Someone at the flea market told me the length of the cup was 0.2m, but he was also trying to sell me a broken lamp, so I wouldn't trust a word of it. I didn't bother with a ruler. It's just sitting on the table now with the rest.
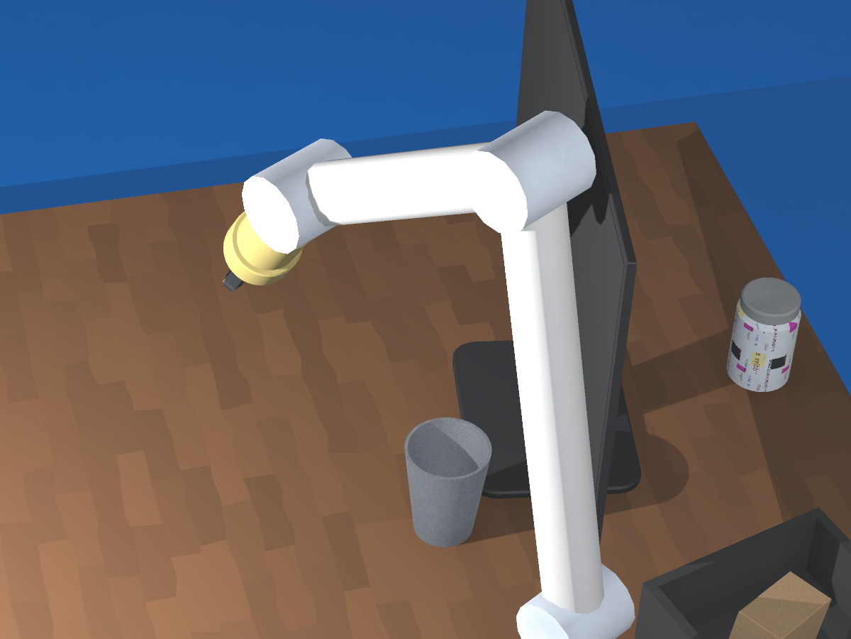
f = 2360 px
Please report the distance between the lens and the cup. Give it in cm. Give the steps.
Real span: about 12.3 cm
Edges: (424, 542), (455, 418)
Span in pixels = sqrt((455 - 424)^2 + (542 - 418)^2) = 128 px
Distance from the camera = focal length * real span / span in pixels = 2360 * 12.3 / 128 = 226.8 cm
